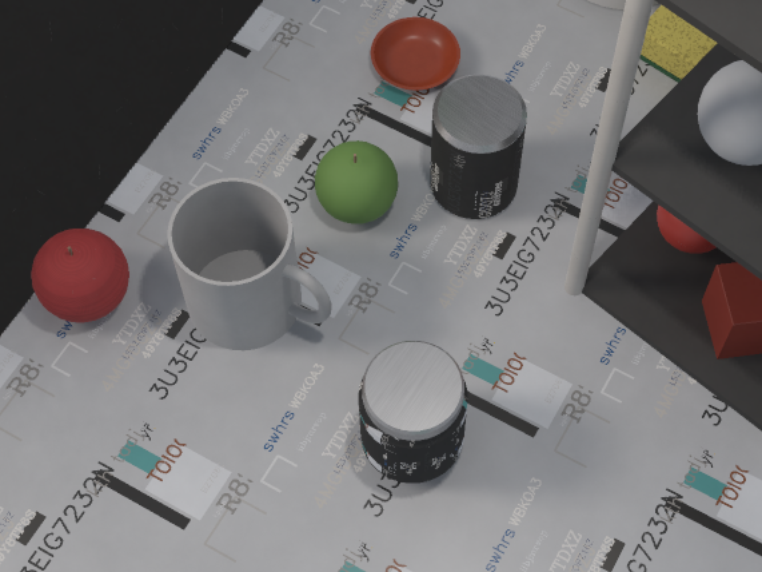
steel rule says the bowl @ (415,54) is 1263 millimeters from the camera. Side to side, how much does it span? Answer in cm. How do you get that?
Distance from the camera ≈ 126.3 cm (from the question)
Endpoints: (371, 54), (459, 54)
Apparent span = 459 - 371 = 88 px
Focal length ≈ 1430 px
Actual span = distance from the camera · apparent span / focal length = 126.3 · 88 / 1430 = 7.8 cm
